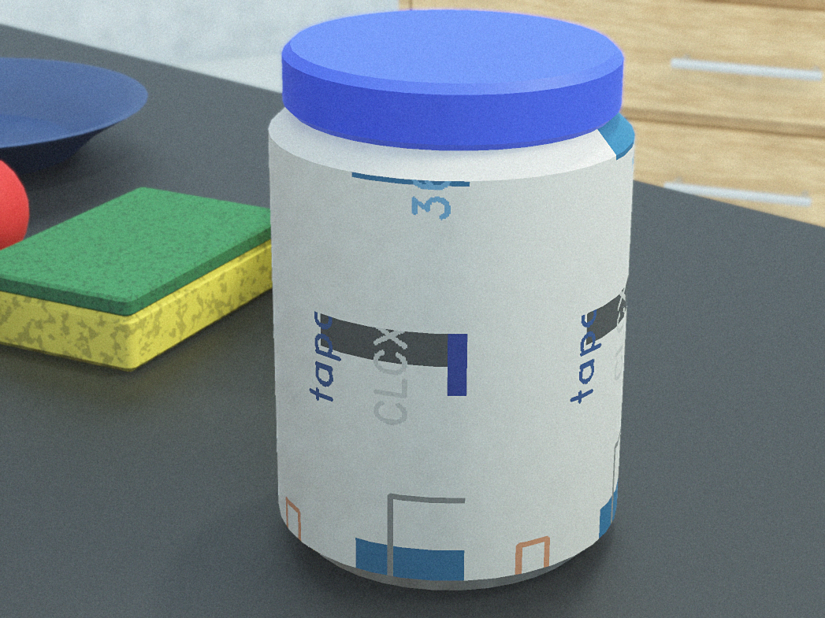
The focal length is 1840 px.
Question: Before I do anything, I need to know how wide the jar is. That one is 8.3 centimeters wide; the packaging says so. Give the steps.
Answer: Real size ~ 8.3 cm (your figure)
Answer: 8.3 cm
